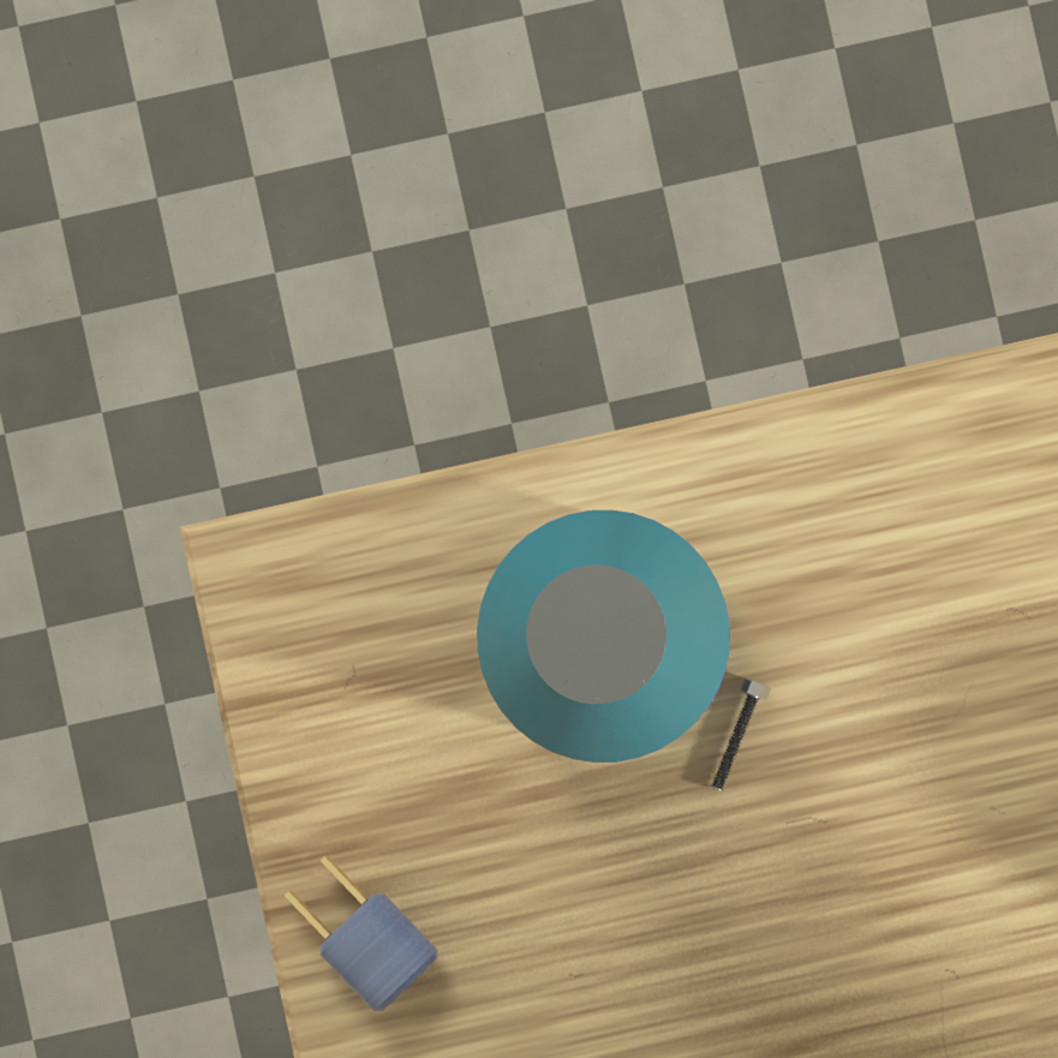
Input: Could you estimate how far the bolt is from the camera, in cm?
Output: 96.5 cm
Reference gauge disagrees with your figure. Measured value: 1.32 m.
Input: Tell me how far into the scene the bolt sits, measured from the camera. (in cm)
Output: 132 cm
